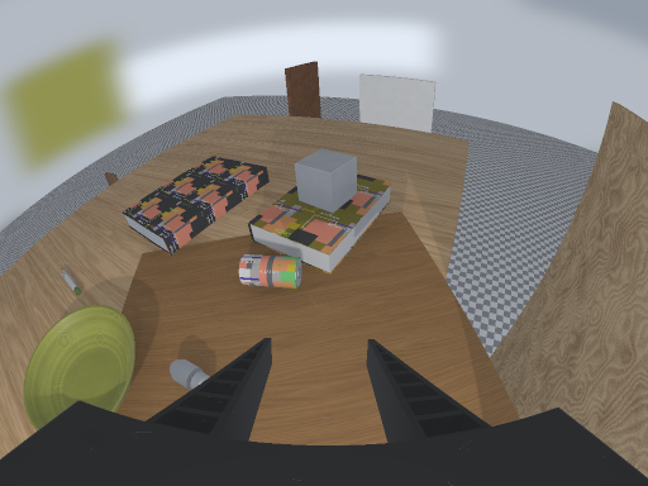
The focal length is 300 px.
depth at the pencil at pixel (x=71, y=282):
32 centimetres
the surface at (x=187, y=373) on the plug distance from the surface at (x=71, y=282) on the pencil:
27.6 centimetres
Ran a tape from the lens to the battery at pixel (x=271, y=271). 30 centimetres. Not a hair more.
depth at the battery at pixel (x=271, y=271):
30 centimetres
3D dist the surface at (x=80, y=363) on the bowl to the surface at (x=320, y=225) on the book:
32.8 centimetres
